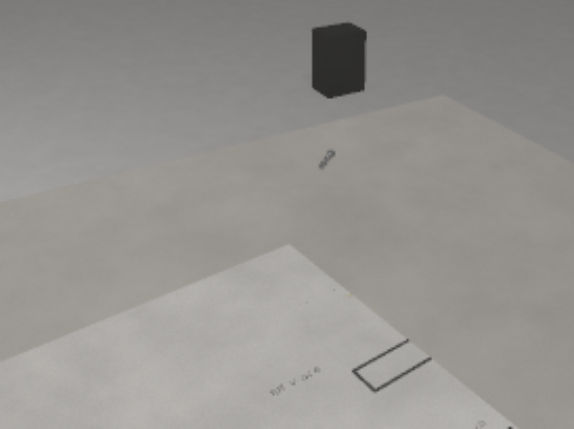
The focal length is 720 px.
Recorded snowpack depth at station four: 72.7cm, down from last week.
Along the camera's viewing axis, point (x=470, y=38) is 273.7cm out.
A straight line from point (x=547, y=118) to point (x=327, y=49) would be 69.7cm long.
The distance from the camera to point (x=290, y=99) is 224.9cm.
